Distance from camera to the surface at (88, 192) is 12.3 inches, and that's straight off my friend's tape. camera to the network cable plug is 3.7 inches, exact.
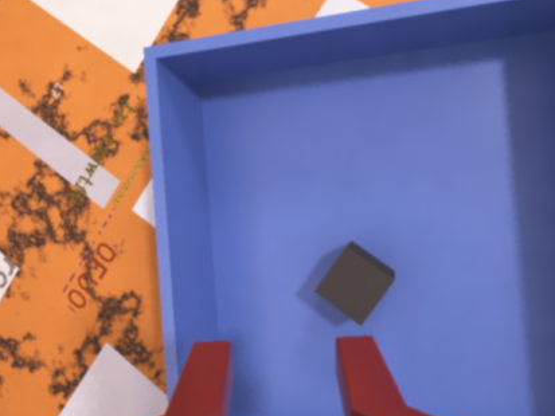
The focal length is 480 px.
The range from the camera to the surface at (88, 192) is 12.3 inches.
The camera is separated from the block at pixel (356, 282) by 9.4 inches.
